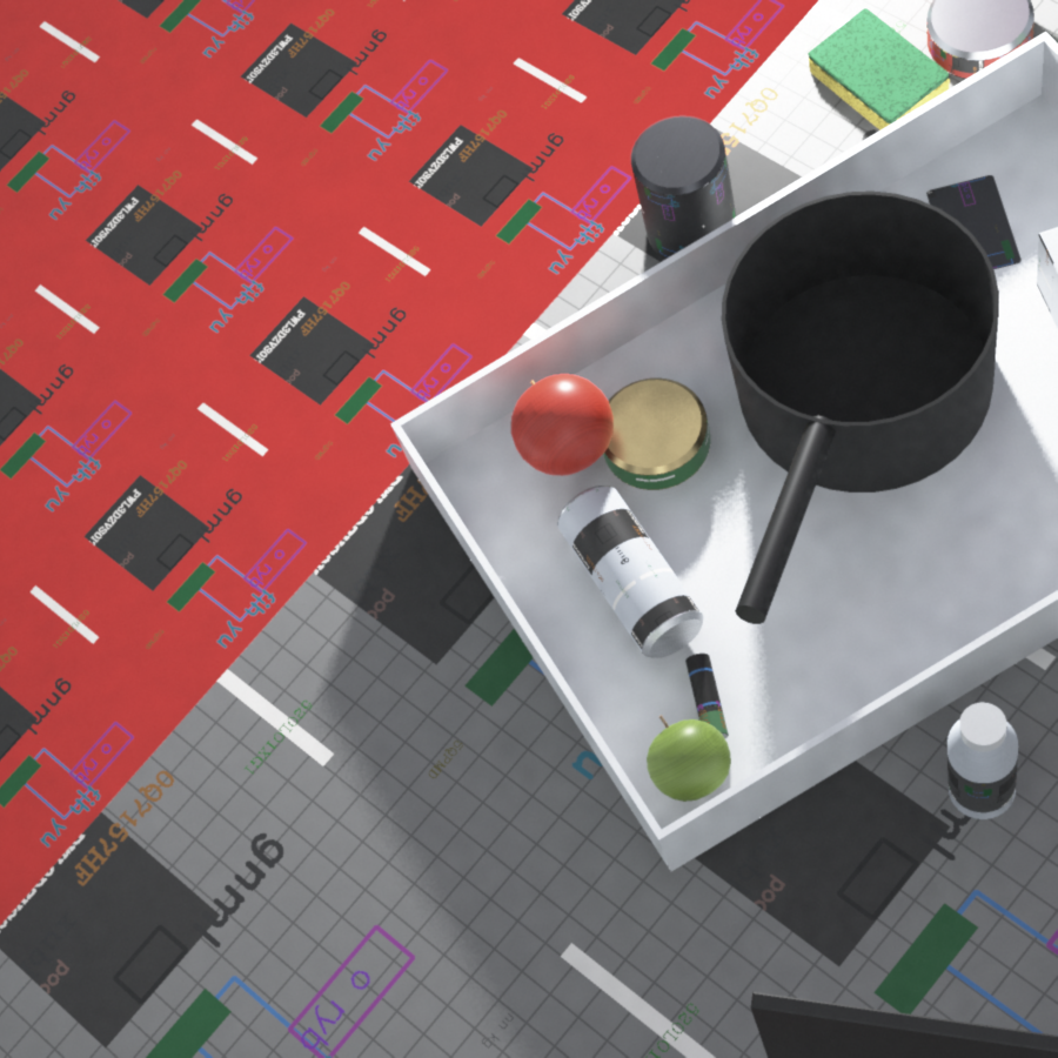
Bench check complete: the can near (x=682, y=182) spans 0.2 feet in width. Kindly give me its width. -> 0.2 feet.
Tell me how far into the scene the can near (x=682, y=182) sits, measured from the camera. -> 4.9 feet.
